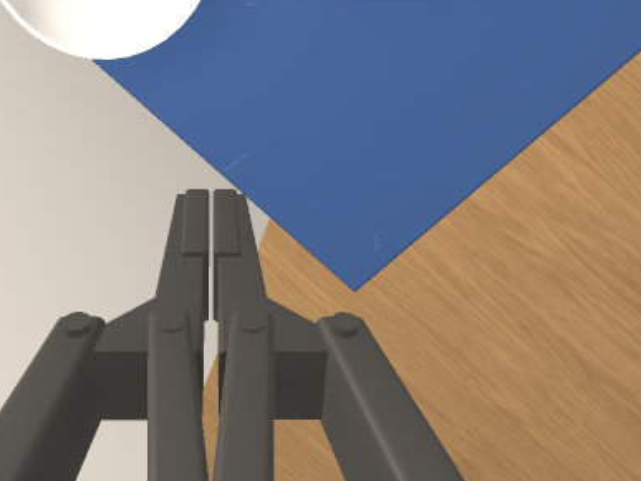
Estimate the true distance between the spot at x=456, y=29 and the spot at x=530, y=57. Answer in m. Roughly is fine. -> 0.04 m
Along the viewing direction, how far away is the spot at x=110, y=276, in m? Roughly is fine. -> 0.56 m
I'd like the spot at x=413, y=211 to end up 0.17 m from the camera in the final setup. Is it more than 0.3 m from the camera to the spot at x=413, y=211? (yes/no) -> yes
